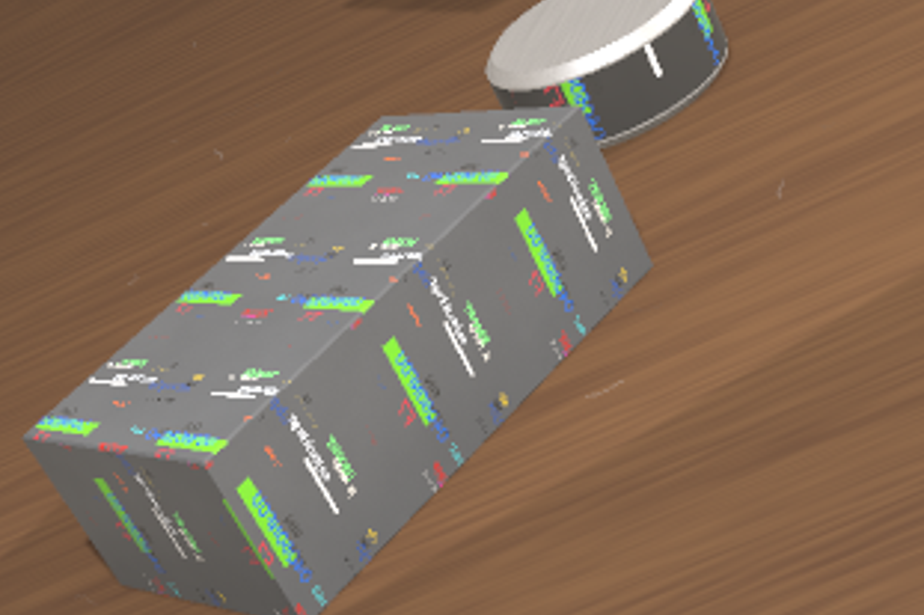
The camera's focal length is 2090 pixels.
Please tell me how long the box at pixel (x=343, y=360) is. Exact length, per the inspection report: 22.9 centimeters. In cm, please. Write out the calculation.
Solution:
True size = 22.9 cm (as stated)
So the length is 22.9 cm.
